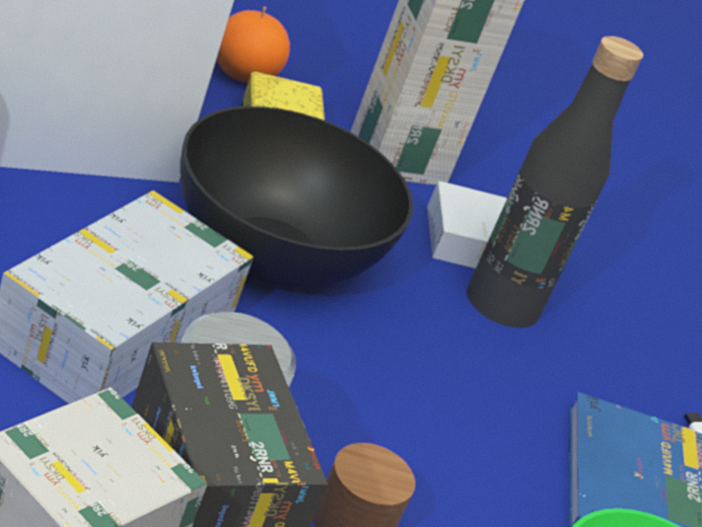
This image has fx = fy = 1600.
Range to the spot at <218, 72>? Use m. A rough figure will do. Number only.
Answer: 1.38
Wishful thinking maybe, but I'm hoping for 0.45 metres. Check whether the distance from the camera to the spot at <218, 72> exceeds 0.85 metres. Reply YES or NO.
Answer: YES
